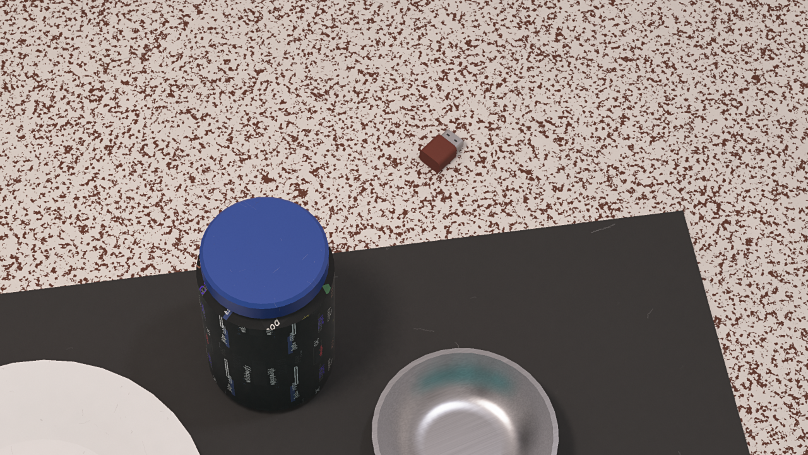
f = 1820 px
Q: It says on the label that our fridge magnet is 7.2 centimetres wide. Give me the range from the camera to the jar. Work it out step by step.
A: Real size ≈ 7.3 cm
Opposite edges: (200, 304), (333, 302)
Apparent size = √((333 - 200)² + (304 - 302)²) = 133 px
Distance = focal length × real size / apparent size = 1820 × 7.3 / 133 = 99.9 cm
